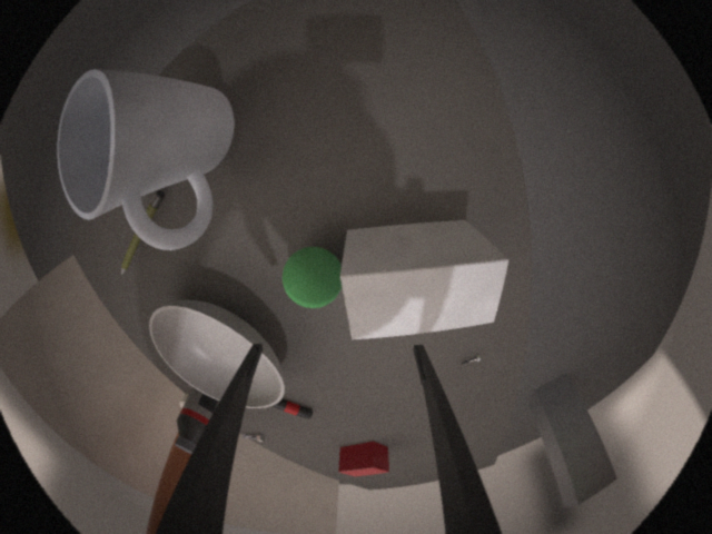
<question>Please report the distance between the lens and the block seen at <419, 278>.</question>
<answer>0.105 m</answer>
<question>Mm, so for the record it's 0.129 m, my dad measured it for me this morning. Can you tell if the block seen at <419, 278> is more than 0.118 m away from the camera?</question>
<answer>Yes</answer>
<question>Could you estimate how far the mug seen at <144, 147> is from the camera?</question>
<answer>0.072 m</answer>
